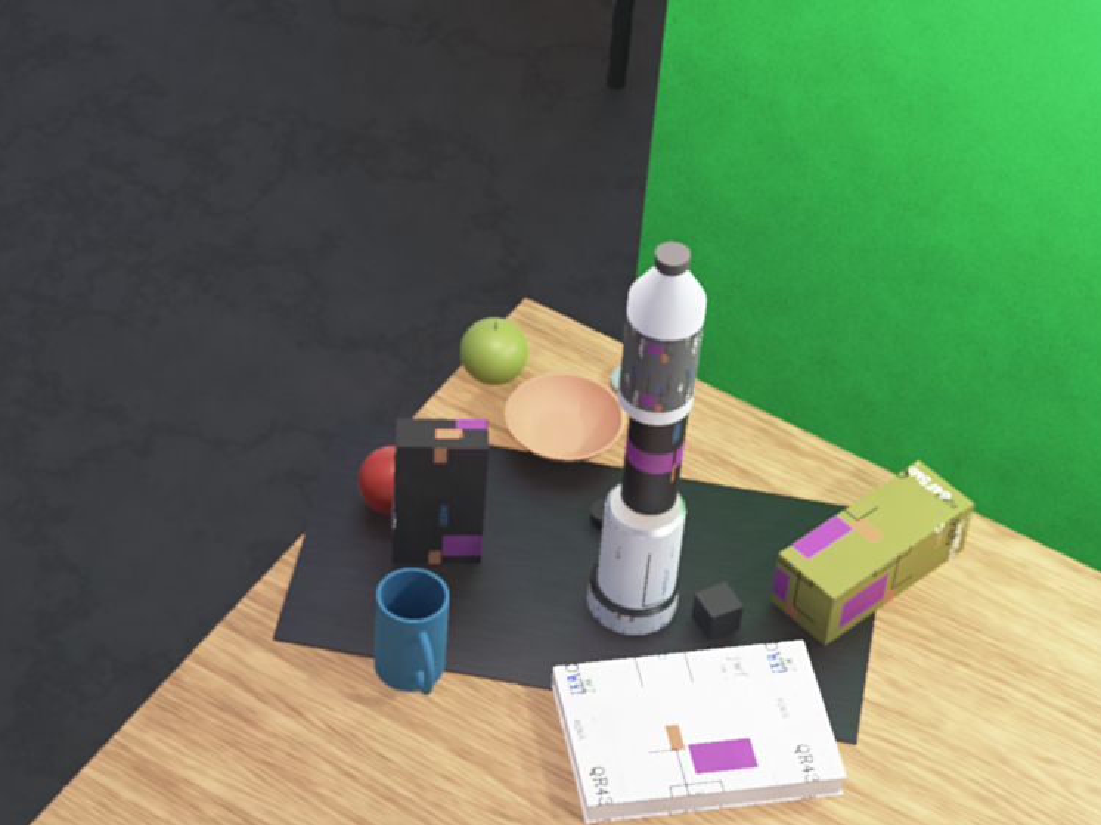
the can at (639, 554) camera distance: 3.04 m
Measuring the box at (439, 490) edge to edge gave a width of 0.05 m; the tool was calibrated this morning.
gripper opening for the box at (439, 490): 0.05 m
